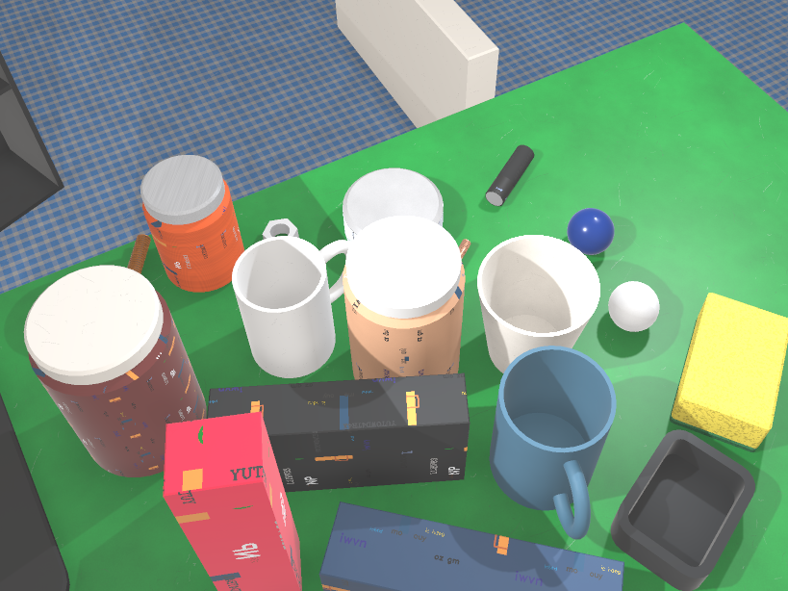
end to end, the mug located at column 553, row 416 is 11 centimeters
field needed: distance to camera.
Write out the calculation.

True span = 11.0 cm (from the question)
Opposite edges: (532, 508), (569, 347)
Apparent span = √((569 - 532)² + (508 - 347)²) = 165 px
Focal length ≈ 880 px
Depth = focal length · true span / apparent span = 880 · 11.0 / 165 = 58.7 cm
